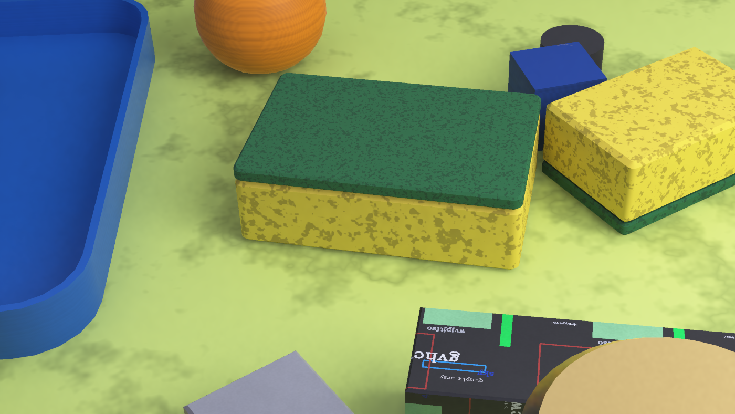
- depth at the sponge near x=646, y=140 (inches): 18.3
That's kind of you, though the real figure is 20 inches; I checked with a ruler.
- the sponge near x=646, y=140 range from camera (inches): 20
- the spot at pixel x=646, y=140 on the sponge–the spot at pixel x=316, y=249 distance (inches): 6
